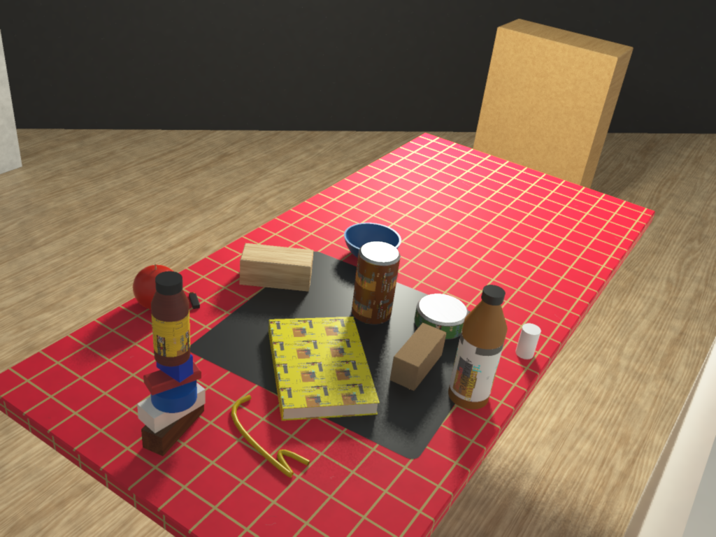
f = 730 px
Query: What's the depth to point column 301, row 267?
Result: approximately 121.5 cm
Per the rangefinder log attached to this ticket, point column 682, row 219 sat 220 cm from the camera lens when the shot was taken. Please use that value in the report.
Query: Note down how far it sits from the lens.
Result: 220 cm
